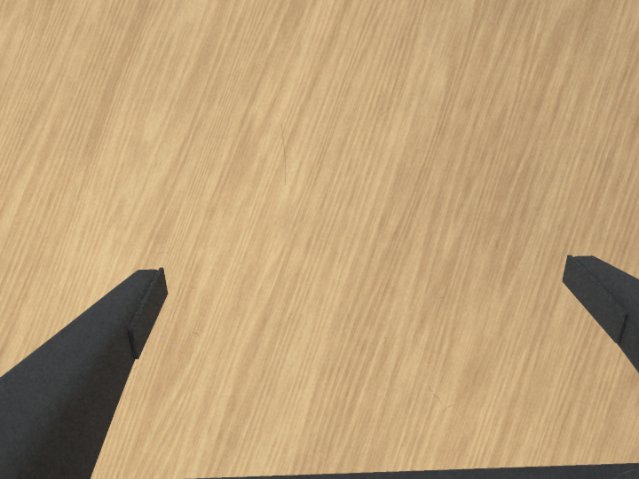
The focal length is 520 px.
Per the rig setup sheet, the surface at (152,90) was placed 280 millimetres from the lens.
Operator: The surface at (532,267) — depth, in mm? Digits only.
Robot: 214
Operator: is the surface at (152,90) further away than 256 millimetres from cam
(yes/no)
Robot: Yes
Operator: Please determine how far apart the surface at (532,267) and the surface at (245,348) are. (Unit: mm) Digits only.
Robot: 132
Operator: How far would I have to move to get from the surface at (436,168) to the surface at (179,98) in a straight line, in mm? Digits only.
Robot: 139
